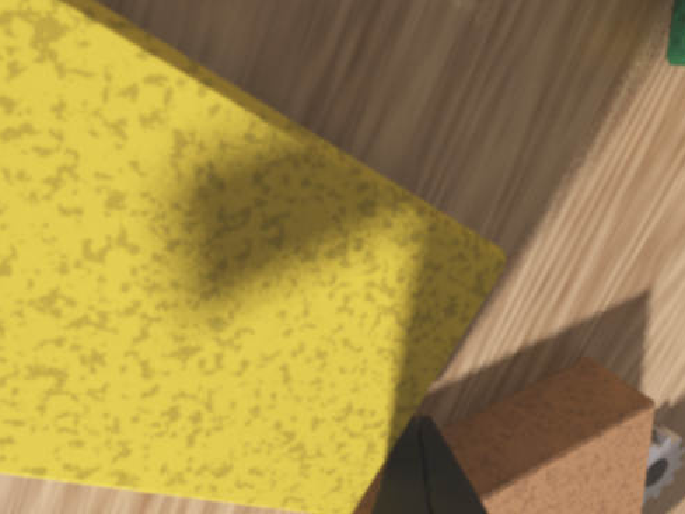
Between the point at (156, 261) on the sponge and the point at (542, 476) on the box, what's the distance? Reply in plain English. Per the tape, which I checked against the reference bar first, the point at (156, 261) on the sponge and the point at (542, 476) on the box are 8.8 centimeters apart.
The segment joining the point at (156, 261) on the sponge and the point at (542, 476) on the box has a length of 8.8 centimeters.
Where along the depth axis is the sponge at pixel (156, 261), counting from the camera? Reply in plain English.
The camera is separated from the sponge at pixel (156, 261) by 5.4 centimeters.
